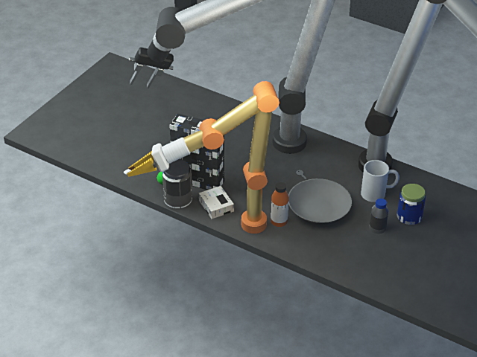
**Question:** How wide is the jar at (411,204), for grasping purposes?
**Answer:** 0.07m

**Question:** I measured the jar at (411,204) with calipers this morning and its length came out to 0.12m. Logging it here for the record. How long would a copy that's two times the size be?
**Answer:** 0.24m

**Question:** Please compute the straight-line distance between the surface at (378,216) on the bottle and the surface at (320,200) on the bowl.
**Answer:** 0.22m

